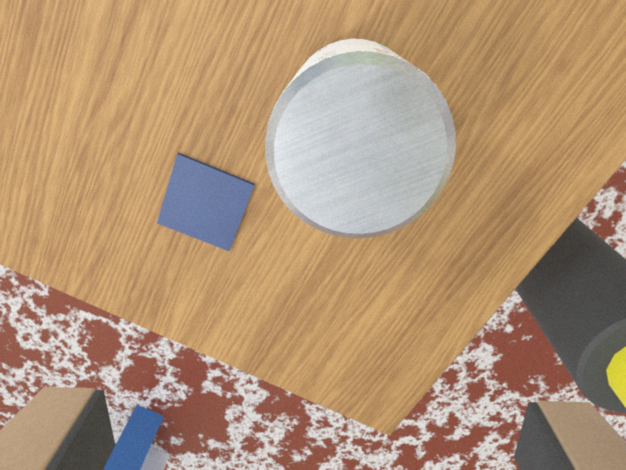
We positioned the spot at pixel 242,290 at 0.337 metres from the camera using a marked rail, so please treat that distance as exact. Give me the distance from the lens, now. That's 0.337 metres.
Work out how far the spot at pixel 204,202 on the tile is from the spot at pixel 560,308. I get 0.279 metres.
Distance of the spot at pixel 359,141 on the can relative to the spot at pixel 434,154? Straight line: 0.029 metres.
